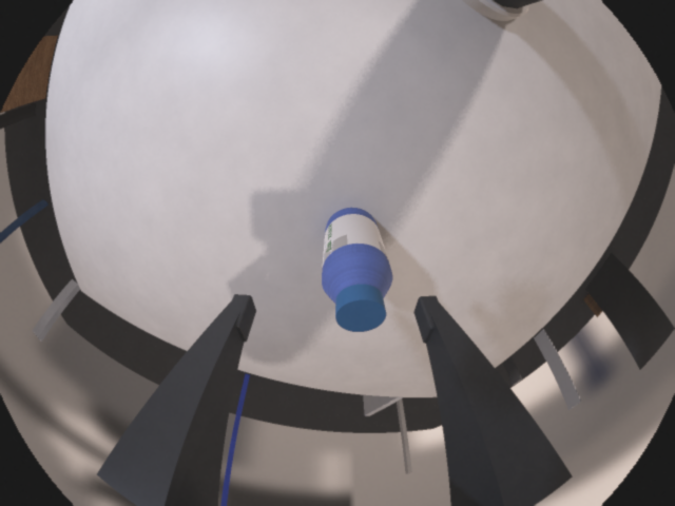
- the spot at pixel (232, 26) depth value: 10 cm
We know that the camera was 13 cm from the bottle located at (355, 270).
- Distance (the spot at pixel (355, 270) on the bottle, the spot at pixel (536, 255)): 27 cm
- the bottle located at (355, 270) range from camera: 13 cm
